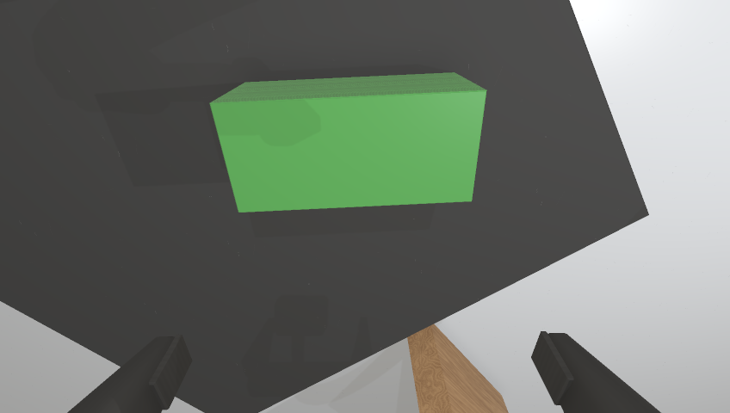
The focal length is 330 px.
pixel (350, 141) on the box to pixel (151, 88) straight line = 8.6 inches
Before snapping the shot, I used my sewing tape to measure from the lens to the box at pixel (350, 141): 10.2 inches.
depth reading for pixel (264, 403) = 23.1 inches
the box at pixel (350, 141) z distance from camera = 10.2 inches
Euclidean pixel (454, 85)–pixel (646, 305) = 64.5 inches
